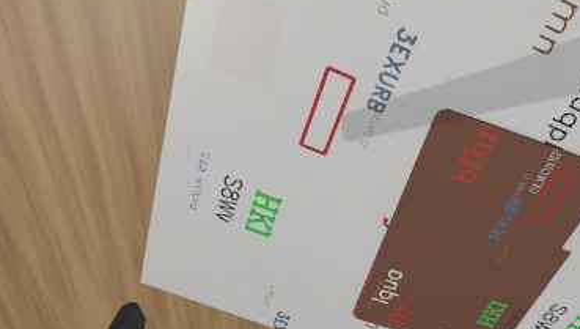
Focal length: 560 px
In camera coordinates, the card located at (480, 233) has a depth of 15.6 cm.
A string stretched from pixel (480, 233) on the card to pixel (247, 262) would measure 7.7 cm.
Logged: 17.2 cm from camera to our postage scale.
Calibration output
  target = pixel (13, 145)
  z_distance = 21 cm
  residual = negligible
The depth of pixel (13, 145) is 21 cm.
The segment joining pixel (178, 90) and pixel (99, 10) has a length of 4.1 cm.
